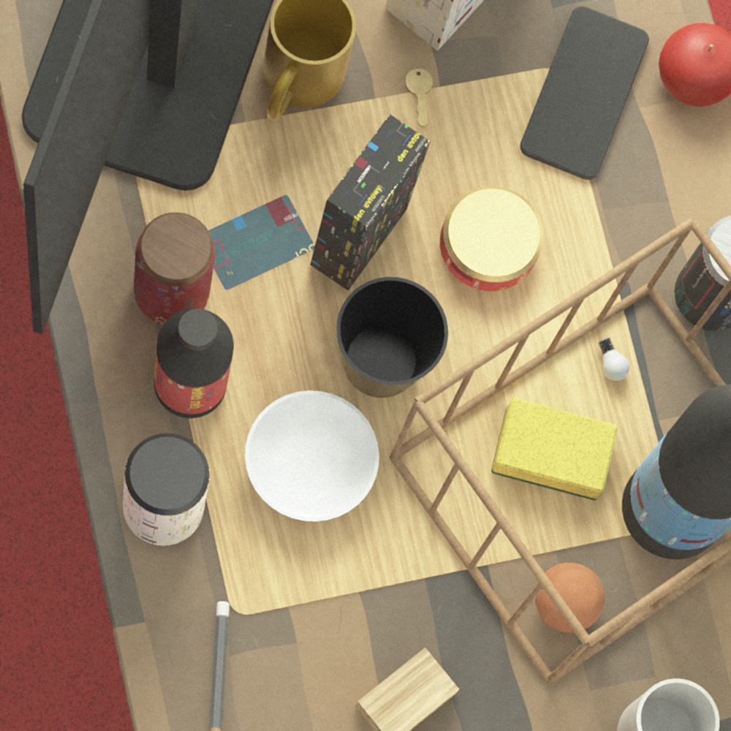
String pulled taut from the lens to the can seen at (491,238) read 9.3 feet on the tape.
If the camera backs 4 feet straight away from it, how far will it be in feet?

Going by the figure you gave, it's 13.3 feet.

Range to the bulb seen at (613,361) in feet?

Along the camera's viewing axis, the bulb seen at (613,361) is 9.3 feet out.

